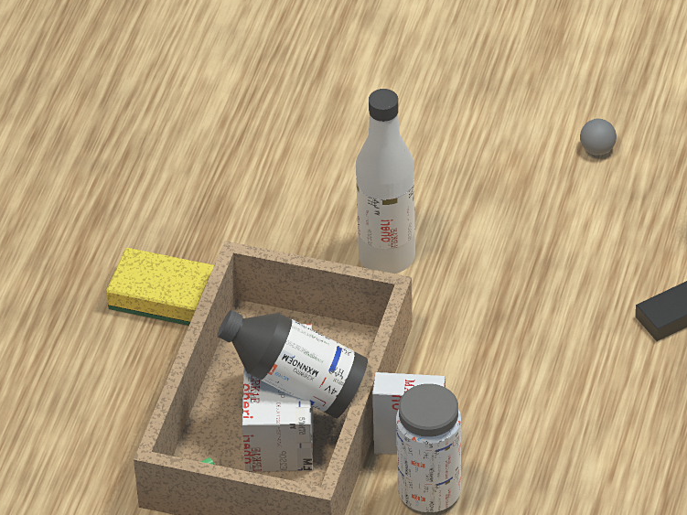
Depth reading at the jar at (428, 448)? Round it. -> 3.4 m
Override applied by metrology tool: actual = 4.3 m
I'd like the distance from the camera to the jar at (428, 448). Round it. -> 4.3 m
